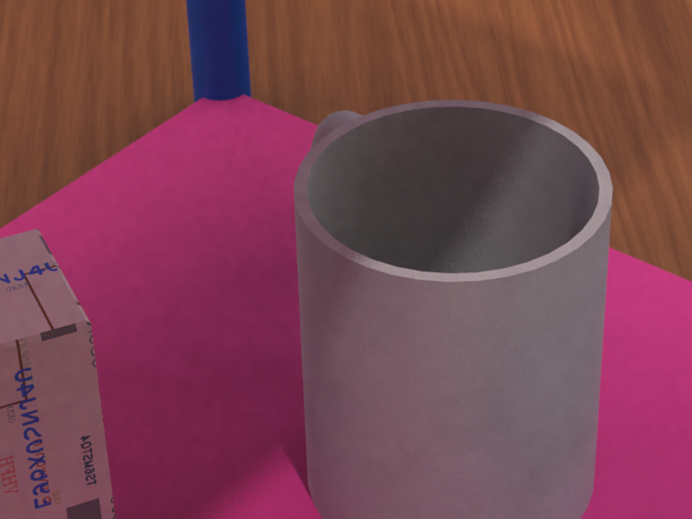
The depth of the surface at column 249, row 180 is 634 mm.
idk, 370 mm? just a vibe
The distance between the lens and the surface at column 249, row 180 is 634 mm.
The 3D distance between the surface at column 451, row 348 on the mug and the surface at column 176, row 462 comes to 107 mm.
